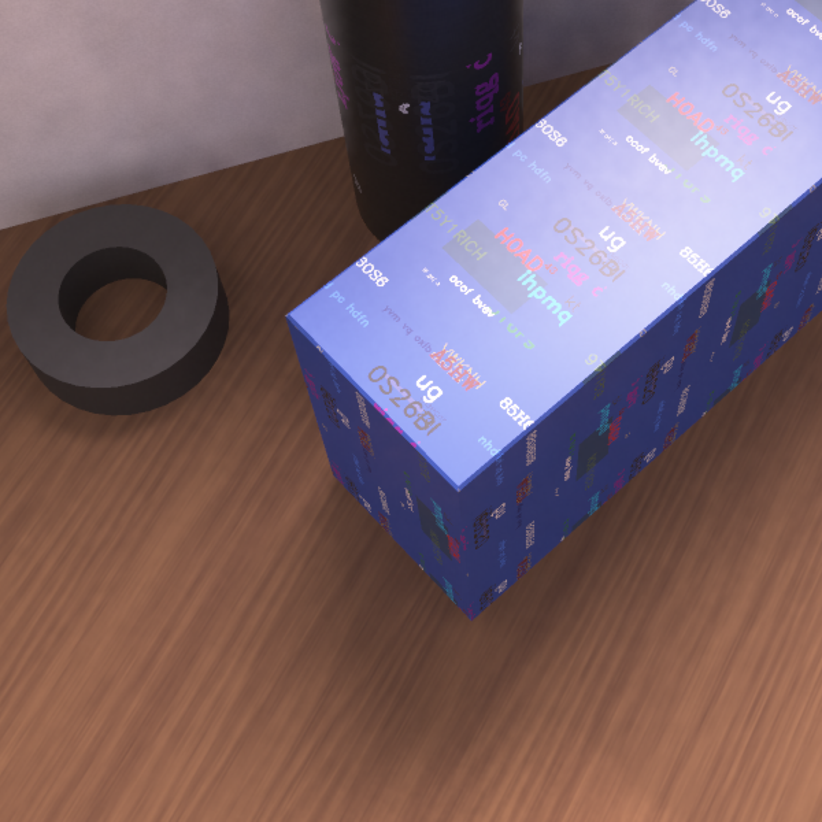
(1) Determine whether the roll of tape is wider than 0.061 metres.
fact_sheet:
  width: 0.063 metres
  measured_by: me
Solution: Yes
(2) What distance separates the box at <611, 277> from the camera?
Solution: 0.369 metres
